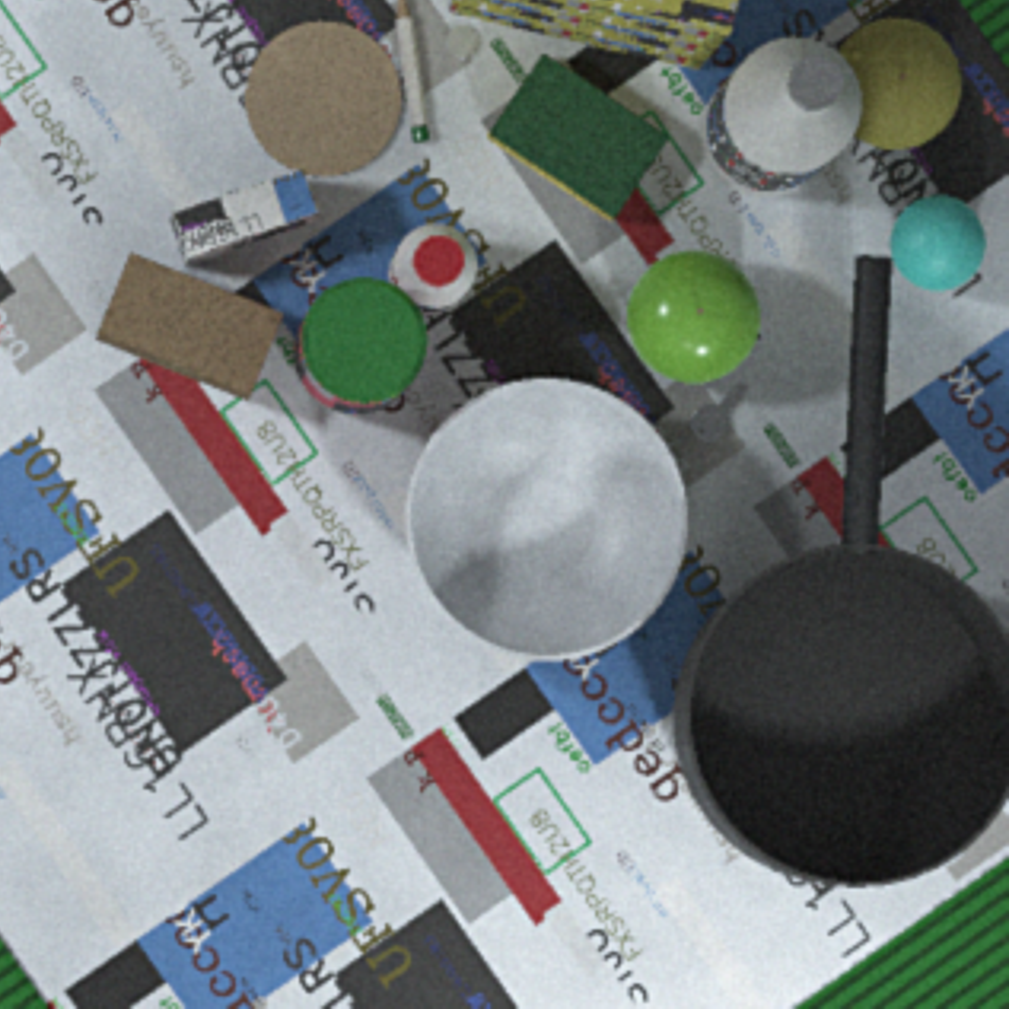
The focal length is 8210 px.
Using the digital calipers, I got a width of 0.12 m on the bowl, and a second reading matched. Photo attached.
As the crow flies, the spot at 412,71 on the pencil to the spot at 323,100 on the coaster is 0.04 m.
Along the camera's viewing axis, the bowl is 3.56 m out.
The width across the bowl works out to 0.12 m.
